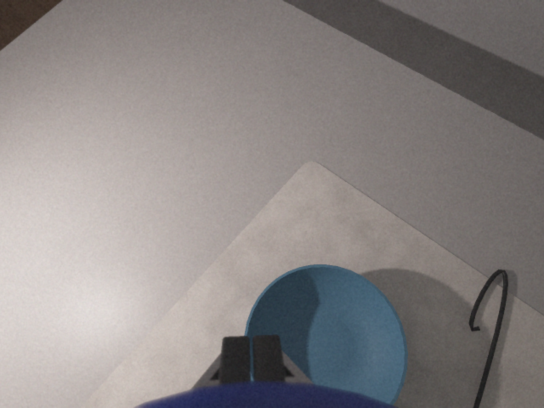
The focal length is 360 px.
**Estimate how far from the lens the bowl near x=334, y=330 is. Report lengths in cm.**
40 centimetres, roughly.

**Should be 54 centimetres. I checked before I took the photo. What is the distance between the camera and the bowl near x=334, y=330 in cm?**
Based on your figure, 54 centimetres.

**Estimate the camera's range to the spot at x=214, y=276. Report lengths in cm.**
That's 61 centimetres.

